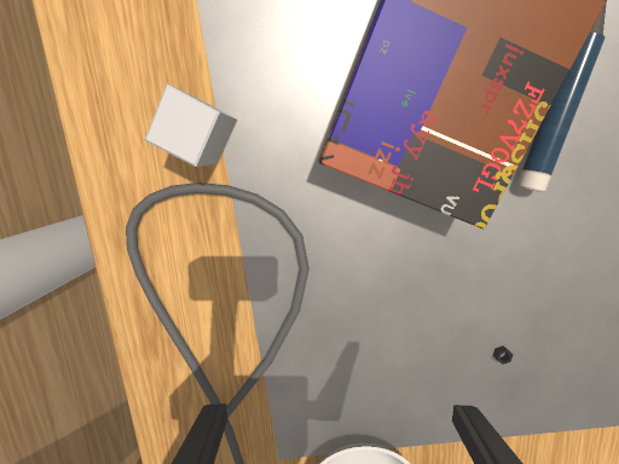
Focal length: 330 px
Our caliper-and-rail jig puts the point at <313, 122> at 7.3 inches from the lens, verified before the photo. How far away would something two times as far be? That would be 14.6 inches.
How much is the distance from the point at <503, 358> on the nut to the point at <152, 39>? Straight line: 11.3 inches.
